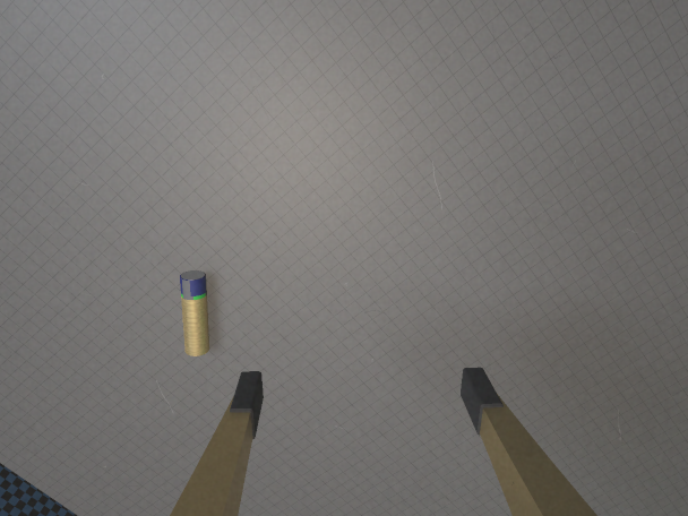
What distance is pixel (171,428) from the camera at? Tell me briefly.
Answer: The camera is separated from pixel (171,428) by 30 cm.
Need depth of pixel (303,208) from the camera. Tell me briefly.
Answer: The range from the camera to pixel (303,208) is 25 cm.
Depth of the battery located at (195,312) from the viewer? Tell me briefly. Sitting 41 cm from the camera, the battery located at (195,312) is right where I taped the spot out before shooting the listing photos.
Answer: The battery located at (195,312) has a depth from the camera of 41 cm.
